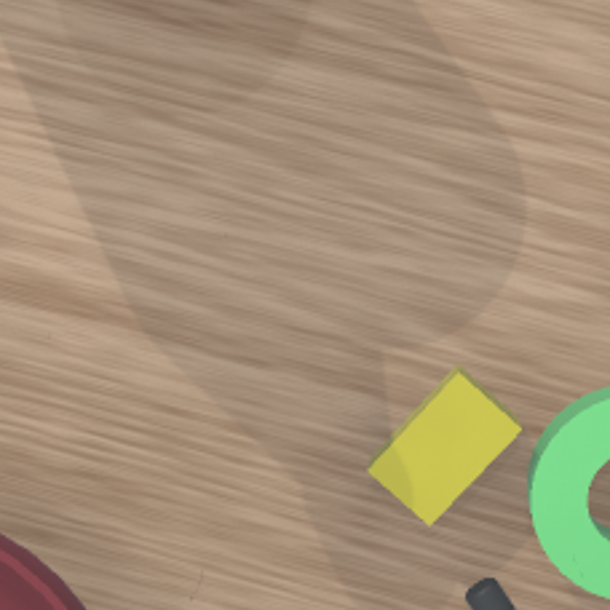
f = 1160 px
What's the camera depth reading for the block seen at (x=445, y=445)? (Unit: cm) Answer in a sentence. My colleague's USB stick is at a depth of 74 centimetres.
The range from the camera to the block seen at (x=445, y=445) is 35.3 centimetres.

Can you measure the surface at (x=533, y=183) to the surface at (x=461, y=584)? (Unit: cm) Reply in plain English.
Straight-line distance, the surface at (x=533, y=183) to the surface at (x=461, y=584): 13.1 centimetres.

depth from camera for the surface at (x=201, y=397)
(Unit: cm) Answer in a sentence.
The surface at (x=201, y=397) sits 38.1 centimetres from the camera.

